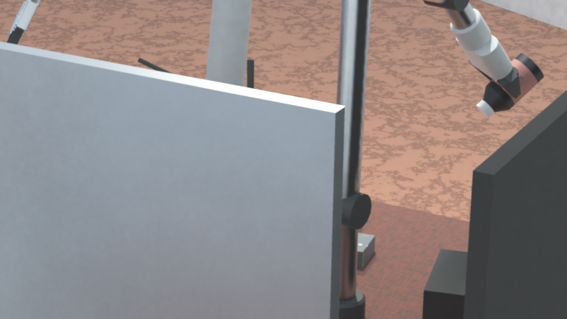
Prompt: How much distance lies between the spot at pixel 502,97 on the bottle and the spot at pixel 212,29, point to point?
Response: 0.49 meters

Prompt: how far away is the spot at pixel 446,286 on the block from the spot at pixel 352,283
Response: 0.15 meters

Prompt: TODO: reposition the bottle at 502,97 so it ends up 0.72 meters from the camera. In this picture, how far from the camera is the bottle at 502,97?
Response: 2.54 meters

